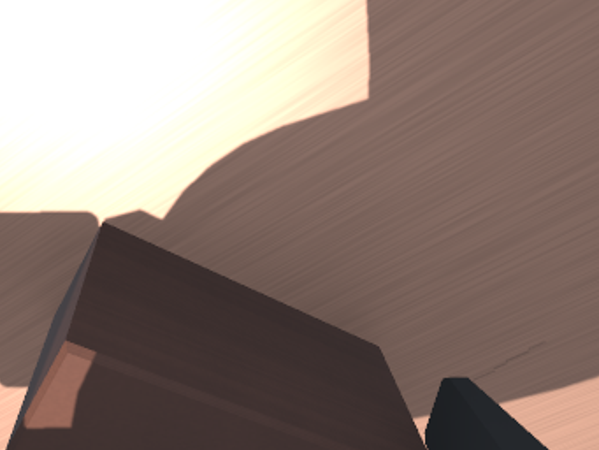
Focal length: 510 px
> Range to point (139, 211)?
9.1 cm
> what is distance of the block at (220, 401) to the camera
7 cm
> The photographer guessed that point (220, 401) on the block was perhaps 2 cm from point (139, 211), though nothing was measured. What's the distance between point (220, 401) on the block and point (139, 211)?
3.9 cm
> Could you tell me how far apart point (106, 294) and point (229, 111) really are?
3.6 cm
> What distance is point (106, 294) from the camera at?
7.3 cm
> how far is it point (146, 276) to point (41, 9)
4.5 cm
